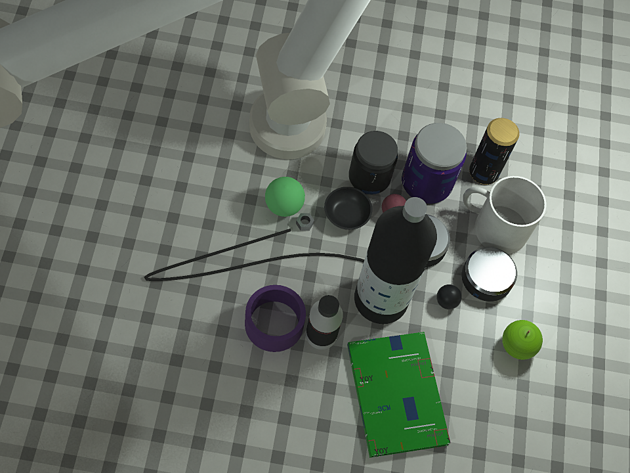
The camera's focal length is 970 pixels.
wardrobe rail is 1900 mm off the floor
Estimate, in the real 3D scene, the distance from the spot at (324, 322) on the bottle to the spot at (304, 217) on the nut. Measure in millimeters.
approximately 239 mm
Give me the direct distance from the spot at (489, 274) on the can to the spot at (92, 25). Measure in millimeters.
approximately 733 mm
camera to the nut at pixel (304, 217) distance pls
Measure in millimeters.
approximately 1600 mm
